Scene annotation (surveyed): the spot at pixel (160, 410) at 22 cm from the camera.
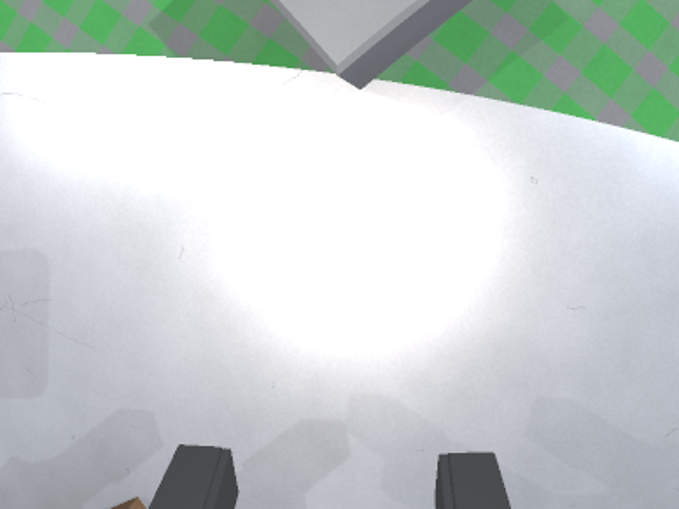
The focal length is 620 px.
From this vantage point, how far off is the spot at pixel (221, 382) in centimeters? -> 21.4 centimeters
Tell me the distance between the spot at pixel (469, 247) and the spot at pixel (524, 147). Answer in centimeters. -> 3.6 centimeters
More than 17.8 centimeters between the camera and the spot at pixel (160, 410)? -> yes
